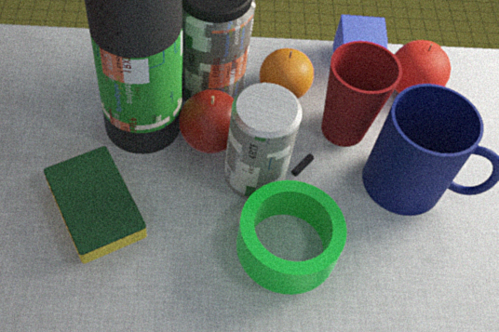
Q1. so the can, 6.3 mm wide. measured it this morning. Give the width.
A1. 6.3 mm can't be right. It looks like about 6.3 cm.

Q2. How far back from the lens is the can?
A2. Looks like 56.1 cm.

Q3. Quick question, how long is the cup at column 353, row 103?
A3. Somewhere around 11.7 cm.

